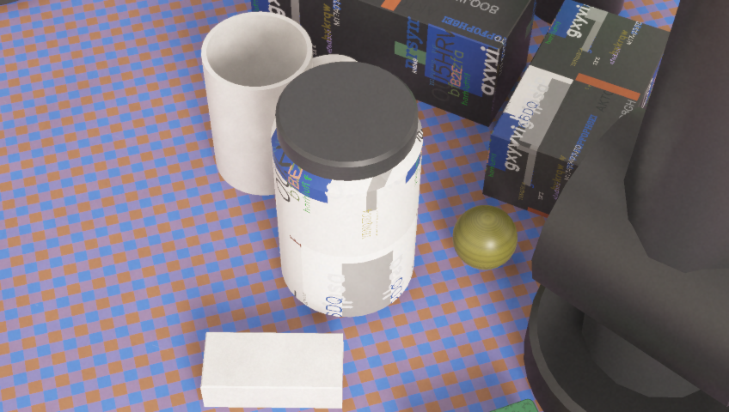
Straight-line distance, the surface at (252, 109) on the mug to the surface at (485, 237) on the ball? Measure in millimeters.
roughly 159 millimetres
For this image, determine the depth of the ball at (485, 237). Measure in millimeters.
roughly 715 millimetres
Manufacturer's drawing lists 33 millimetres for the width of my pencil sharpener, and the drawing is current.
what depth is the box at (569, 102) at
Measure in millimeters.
roughly 749 millimetres
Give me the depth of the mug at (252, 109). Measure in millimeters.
roughly 713 millimetres
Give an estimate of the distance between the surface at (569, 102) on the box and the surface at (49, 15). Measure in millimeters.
roughly 390 millimetres
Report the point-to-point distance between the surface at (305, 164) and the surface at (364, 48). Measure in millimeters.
roughly 220 millimetres
